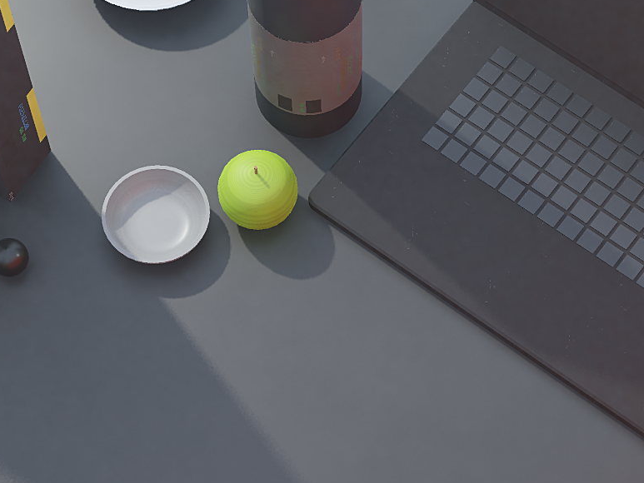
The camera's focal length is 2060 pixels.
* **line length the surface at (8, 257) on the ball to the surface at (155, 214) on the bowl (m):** 0.12
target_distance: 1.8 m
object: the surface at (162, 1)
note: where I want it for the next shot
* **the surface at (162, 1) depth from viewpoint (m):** 1.73
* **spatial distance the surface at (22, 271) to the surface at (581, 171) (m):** 0.45
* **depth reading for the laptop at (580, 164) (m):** 1.66
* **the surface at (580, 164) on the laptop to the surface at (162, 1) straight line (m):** 0.38
